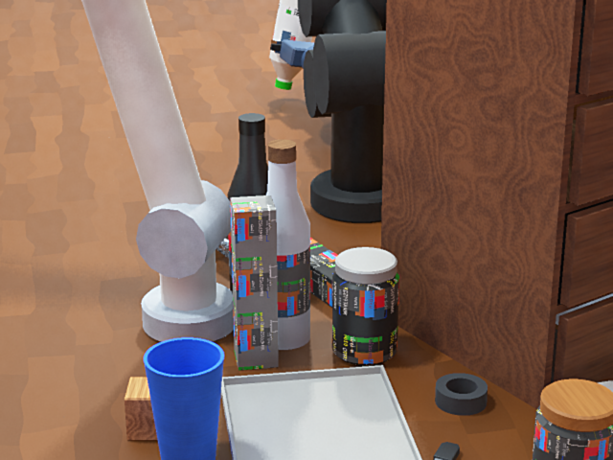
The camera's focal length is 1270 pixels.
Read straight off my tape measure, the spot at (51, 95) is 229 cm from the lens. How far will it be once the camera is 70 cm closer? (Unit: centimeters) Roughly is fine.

159 cm.

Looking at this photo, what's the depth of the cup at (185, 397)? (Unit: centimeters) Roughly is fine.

115 cm.

